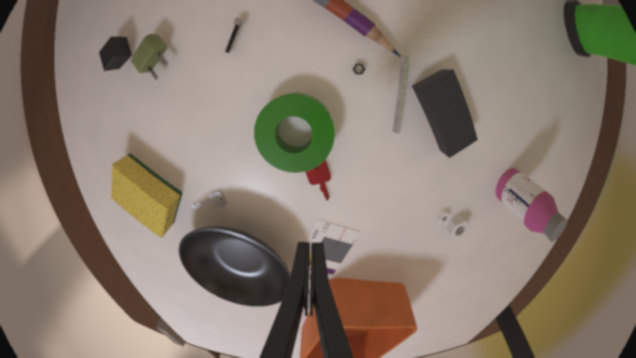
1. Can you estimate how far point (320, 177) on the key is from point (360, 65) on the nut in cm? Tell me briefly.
Just about 11.1 centimetres.
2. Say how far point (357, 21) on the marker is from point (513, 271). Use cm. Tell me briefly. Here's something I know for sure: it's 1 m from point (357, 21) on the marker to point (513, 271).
It comes to 100 centimetres.
